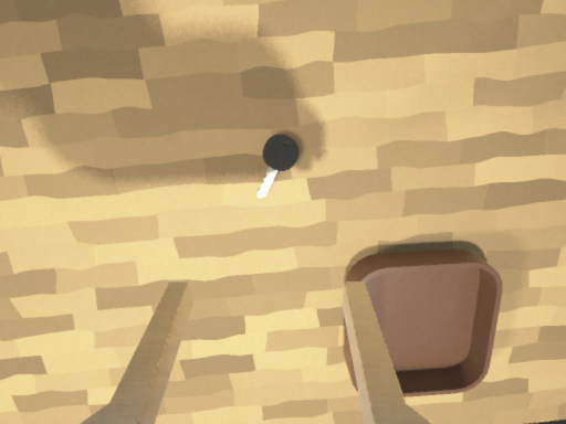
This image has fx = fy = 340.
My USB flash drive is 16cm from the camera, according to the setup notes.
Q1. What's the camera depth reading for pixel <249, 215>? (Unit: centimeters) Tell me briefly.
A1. The distance between the lens and pixel <249, 215> is 24.6cm.

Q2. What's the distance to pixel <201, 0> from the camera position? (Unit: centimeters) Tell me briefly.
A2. Seen from the camera, pixel <201, 0> lies at a depth of 20.5cm.

